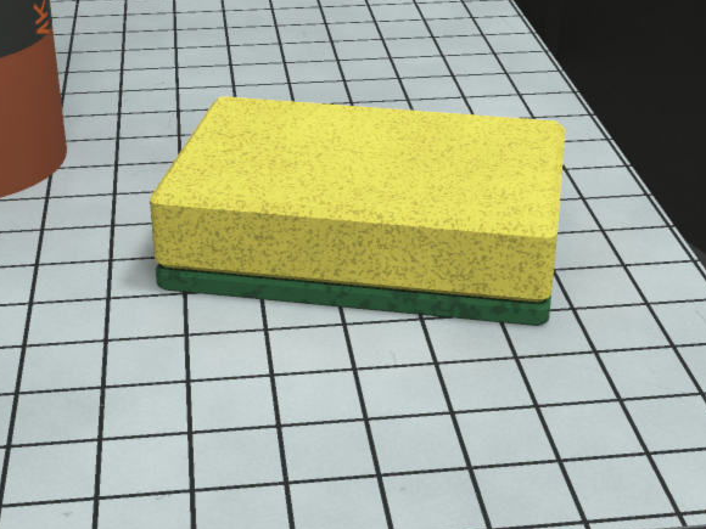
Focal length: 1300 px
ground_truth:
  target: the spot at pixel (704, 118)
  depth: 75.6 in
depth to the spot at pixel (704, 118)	75.6 in
